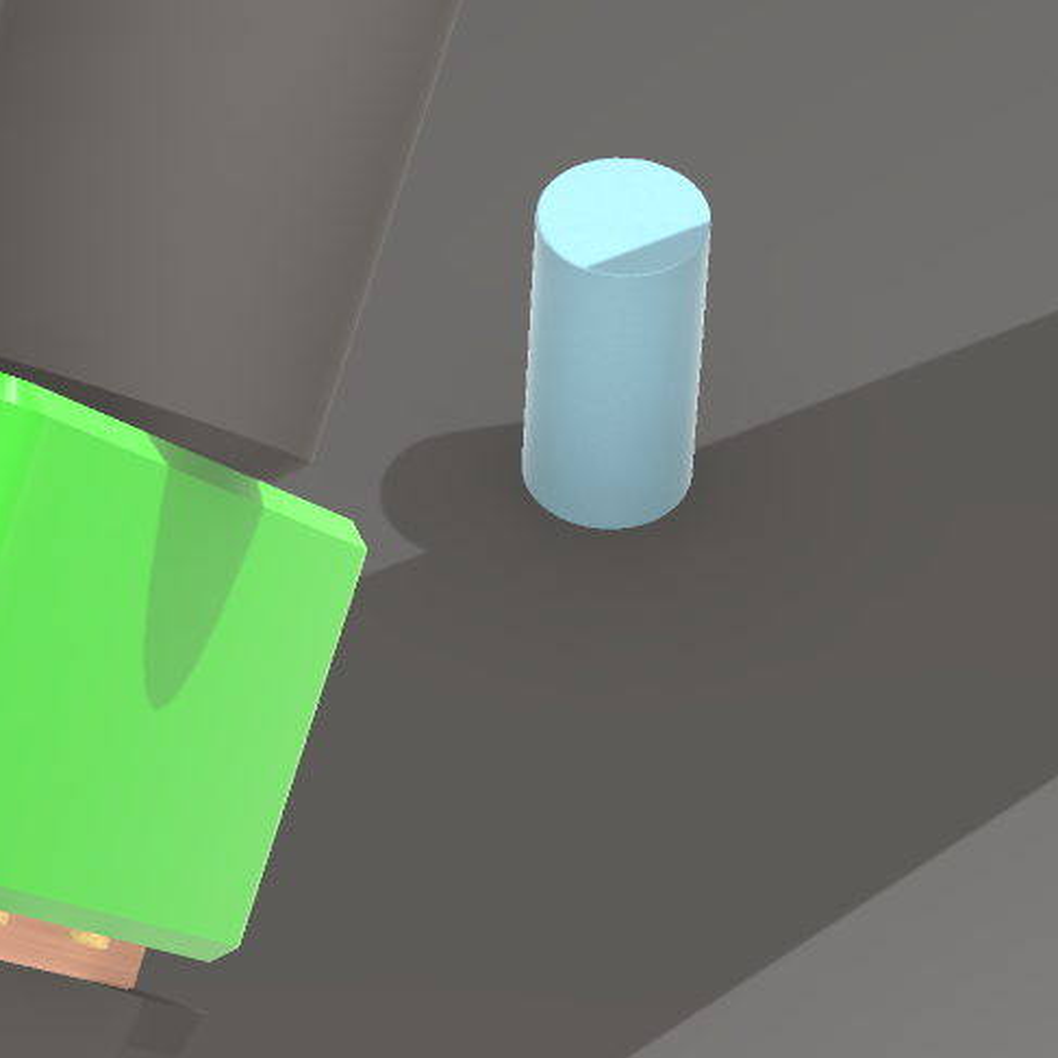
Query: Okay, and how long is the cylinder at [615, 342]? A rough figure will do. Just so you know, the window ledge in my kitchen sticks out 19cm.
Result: around 6cm
